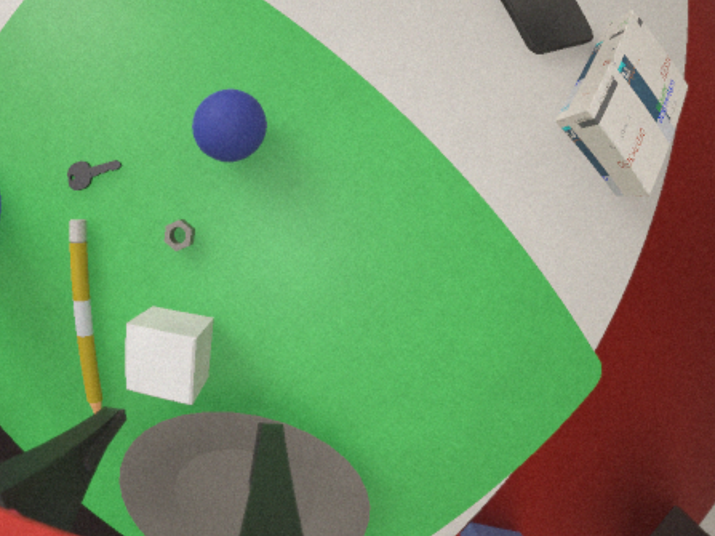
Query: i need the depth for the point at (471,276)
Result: 0.23 m
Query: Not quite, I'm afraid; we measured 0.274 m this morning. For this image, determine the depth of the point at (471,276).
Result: 0.274 m
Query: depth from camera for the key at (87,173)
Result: 0.22 m
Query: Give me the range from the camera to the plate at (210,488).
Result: 0.271 m
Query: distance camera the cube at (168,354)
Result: 0.205 m
